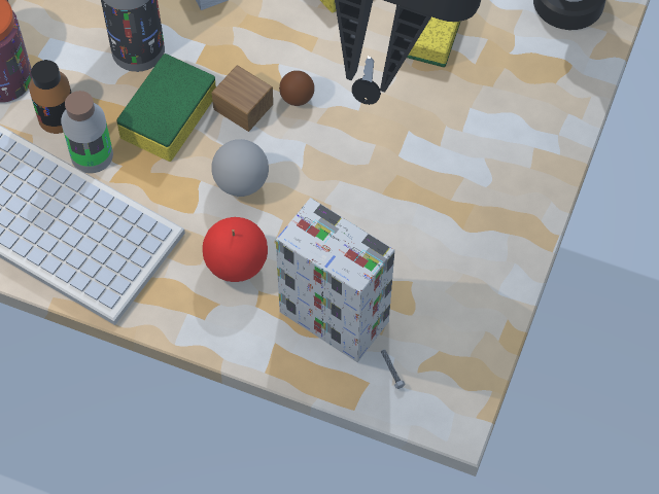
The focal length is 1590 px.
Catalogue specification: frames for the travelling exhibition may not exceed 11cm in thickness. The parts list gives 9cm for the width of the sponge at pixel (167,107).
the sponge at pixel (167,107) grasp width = 9cm
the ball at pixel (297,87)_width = 5cm
